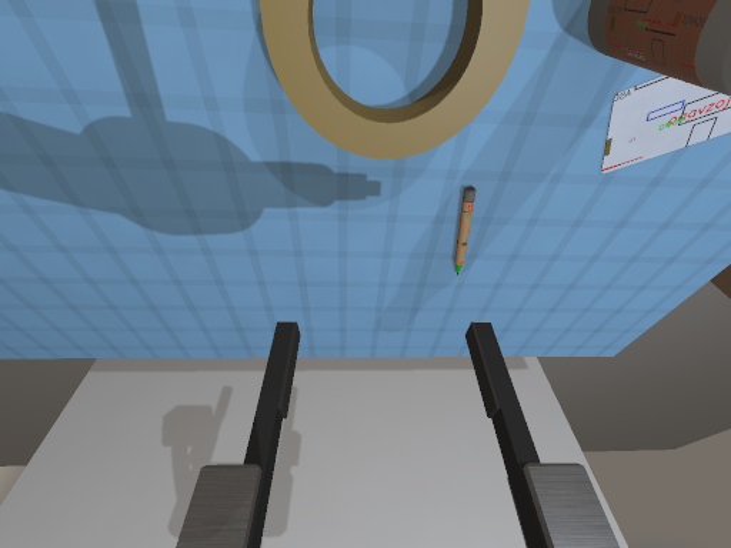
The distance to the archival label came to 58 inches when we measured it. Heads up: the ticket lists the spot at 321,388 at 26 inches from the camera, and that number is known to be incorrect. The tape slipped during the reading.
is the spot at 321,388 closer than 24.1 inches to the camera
yes
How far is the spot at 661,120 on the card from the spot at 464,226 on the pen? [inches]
roughly 5.1 inches
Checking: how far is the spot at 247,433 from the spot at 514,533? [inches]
About 15.6 inches.
